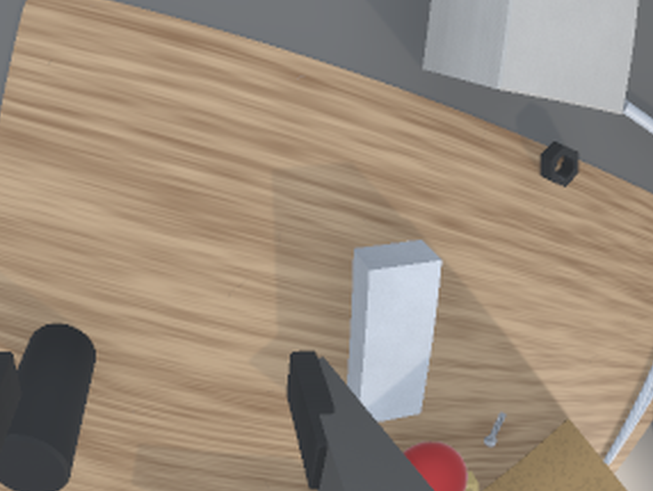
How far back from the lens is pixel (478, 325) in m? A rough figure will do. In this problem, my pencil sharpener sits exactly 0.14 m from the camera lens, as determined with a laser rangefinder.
approx. 0.25 m
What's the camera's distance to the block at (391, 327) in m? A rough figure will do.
approx. 0.21 m
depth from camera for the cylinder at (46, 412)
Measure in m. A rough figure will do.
approx. 0.15 m
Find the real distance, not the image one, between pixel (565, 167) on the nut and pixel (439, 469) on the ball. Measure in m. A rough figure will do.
approx. 0.15 m
